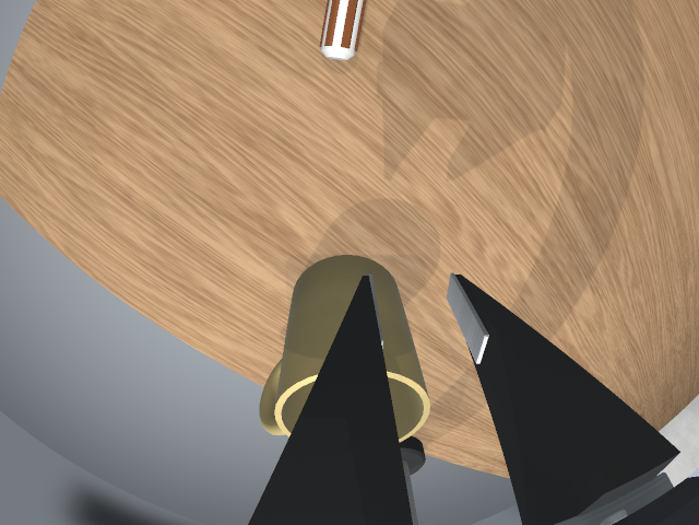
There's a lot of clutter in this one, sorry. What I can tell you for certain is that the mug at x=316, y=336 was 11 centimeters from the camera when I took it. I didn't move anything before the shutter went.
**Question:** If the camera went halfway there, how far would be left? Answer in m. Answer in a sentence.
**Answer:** That would be 0.055 meters.

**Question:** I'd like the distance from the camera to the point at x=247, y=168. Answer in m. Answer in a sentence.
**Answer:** The point at x=247, y=168 sits 0.132 meters from the camera.

